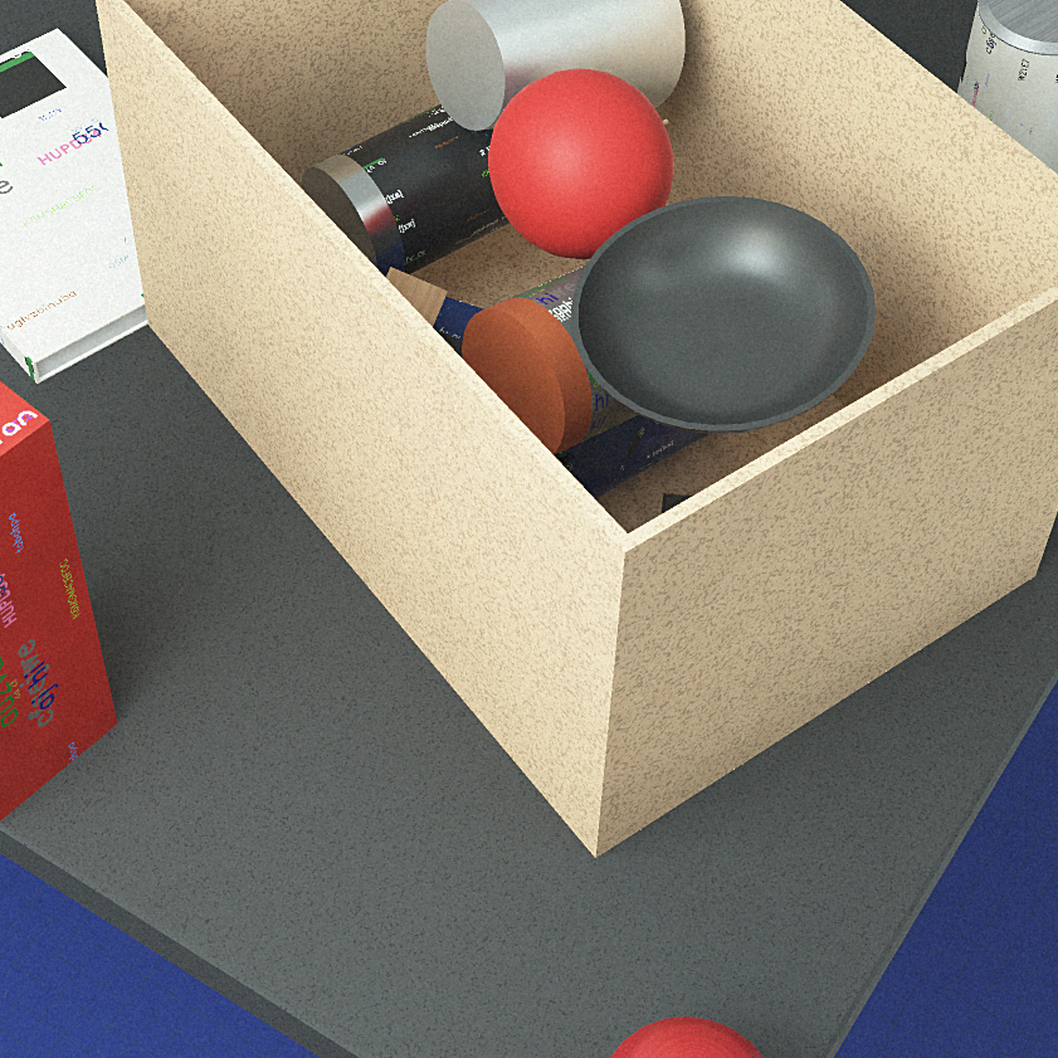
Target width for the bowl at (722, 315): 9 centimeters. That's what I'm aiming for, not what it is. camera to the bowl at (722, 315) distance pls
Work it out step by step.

Real span ≈ 12.2 cm
Opposite edges: (571, 315), (874, 315)
Span in pixels = 874 - 571 = 303 px
Focal length ≈ 2250 px
Distance = focal length · real span / span in pixels = 2250 · 12.2 / 303 = 90.6 cm
